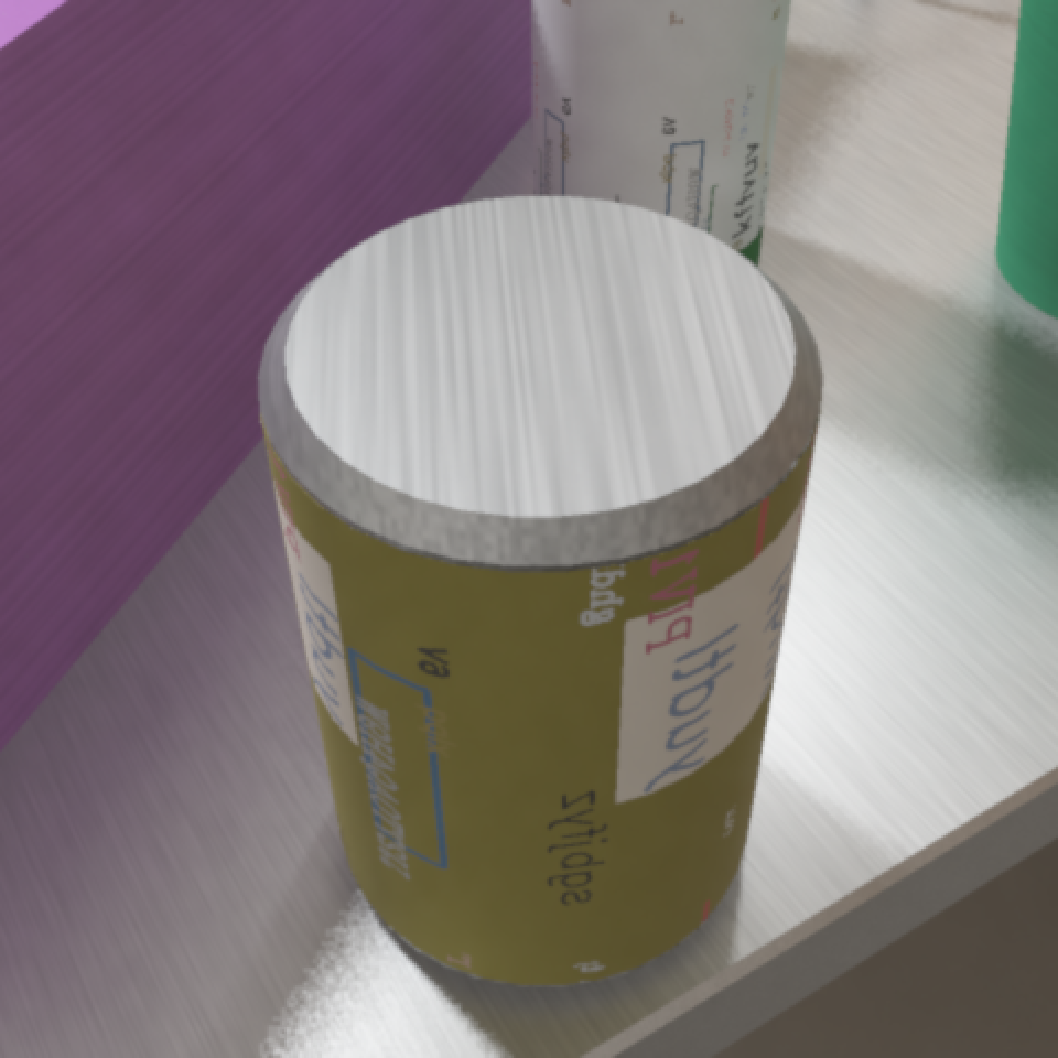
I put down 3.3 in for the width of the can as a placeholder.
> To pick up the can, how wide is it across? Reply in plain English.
I'd put it at 2.7 in.
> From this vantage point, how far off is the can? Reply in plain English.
About 6.6 in from the camera.
